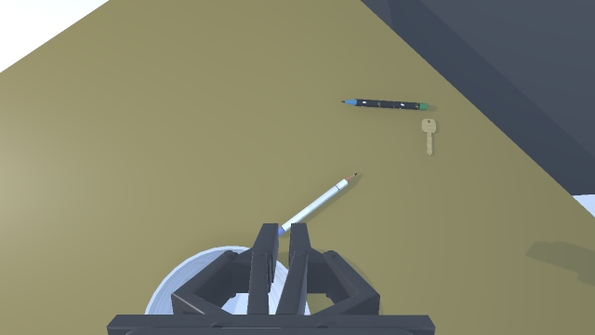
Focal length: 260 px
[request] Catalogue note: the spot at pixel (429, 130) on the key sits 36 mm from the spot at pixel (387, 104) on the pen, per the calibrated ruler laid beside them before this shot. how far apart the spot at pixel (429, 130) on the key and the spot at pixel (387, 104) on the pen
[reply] A straight line from the spot at pixel (429, 130) on the key to the spot at pixel (387, 104) on the pen would be 36 mm long.
